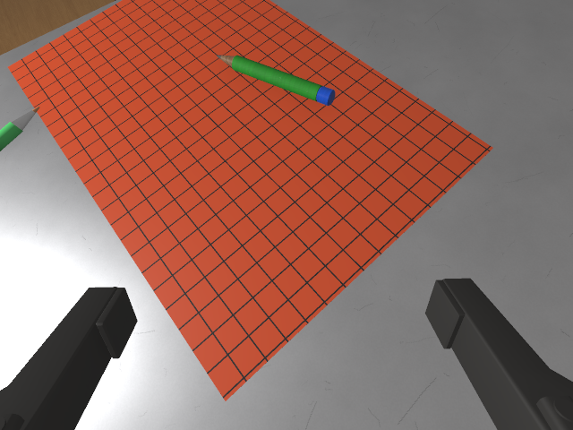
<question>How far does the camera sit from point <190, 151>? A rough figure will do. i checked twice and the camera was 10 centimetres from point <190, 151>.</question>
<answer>The depth is 10 centimetres.</answer>
